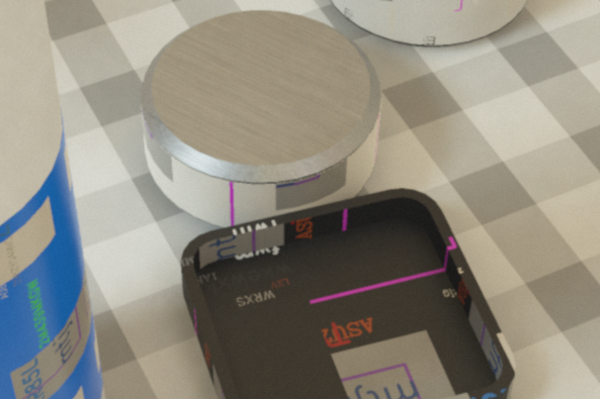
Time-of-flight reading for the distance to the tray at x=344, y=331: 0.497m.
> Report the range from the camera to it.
0.497m
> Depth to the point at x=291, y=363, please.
Around 0.488m
